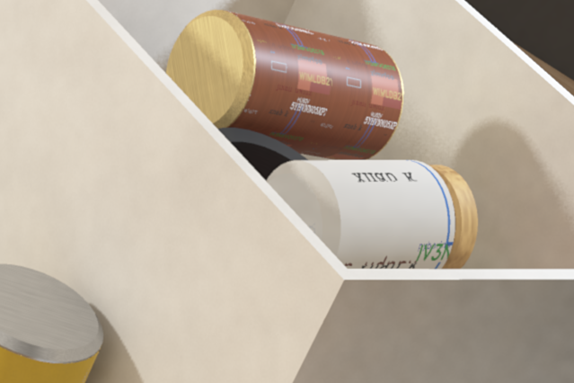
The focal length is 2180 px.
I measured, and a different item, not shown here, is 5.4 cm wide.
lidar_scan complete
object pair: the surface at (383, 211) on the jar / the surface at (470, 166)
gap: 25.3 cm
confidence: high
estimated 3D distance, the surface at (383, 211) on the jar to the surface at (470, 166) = 25.3 cm
